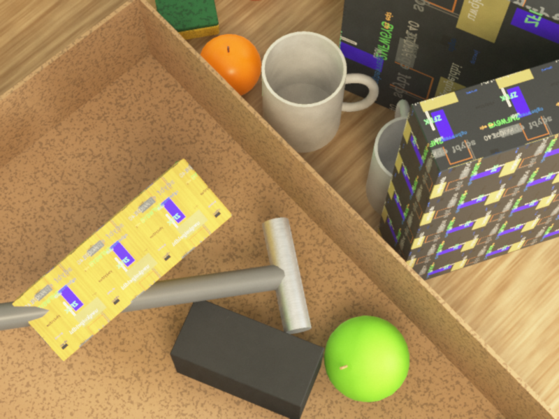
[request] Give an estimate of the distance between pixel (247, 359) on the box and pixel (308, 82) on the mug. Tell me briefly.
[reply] Roughly 346mm.
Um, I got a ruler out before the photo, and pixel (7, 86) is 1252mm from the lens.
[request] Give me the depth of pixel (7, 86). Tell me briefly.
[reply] Using the given value, 1252mm.
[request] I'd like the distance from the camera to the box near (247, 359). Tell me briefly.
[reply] That's 1048mm.
